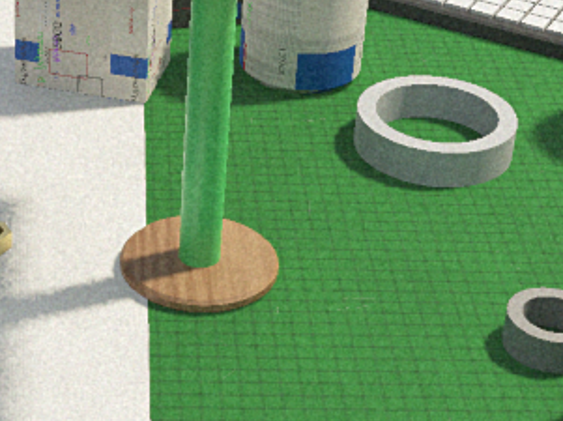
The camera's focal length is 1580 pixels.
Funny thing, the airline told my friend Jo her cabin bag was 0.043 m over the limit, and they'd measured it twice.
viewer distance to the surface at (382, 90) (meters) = 1
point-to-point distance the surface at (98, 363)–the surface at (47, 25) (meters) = 0.29
